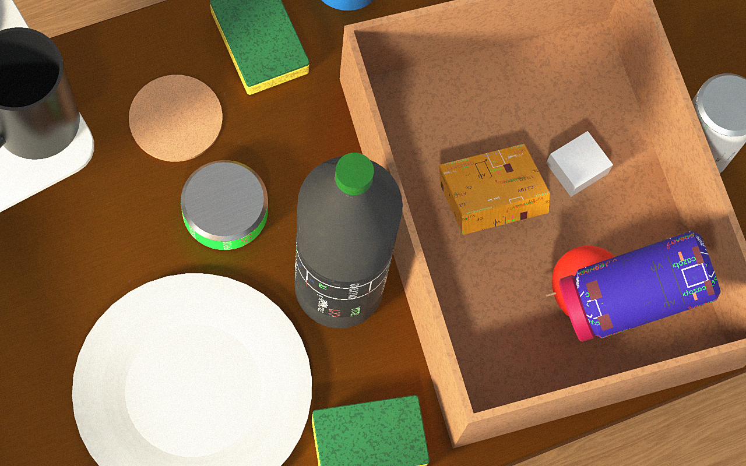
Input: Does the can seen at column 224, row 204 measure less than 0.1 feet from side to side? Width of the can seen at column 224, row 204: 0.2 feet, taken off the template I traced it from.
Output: No.
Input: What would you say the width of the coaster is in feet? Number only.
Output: 0.2
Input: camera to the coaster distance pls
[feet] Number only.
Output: 3.5
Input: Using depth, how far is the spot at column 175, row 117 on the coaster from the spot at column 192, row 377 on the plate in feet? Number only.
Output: 0.6
